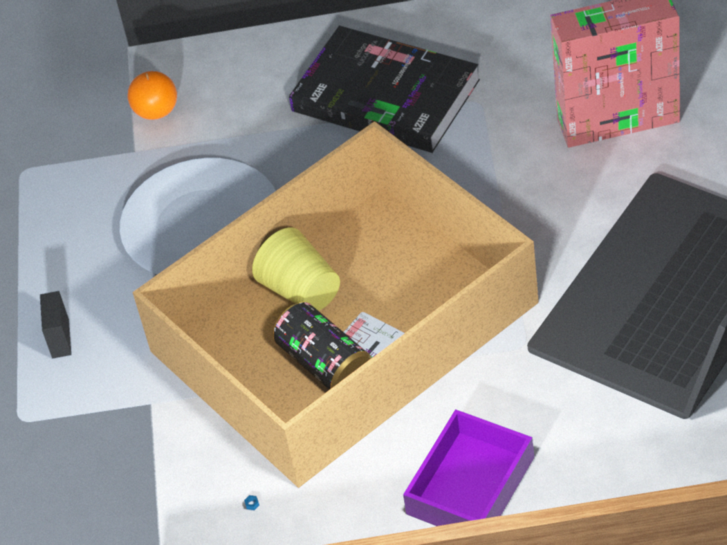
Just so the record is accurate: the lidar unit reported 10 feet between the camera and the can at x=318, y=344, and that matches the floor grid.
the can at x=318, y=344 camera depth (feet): 10
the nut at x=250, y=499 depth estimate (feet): 9.8
